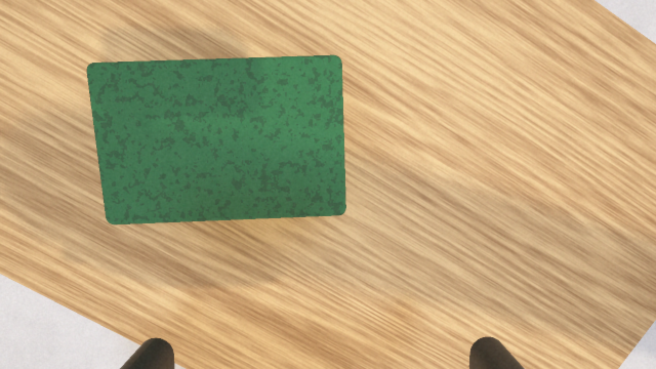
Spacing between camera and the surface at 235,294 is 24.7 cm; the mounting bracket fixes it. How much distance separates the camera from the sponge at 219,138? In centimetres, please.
18.5

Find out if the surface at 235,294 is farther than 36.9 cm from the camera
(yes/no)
no

